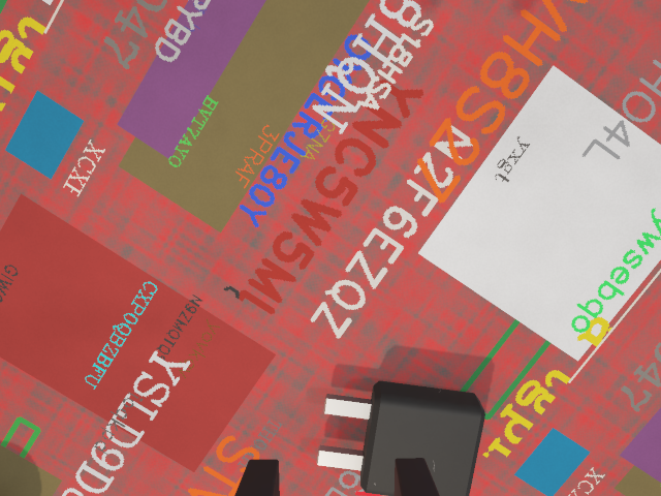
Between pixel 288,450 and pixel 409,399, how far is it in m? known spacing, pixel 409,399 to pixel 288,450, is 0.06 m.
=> 0.06
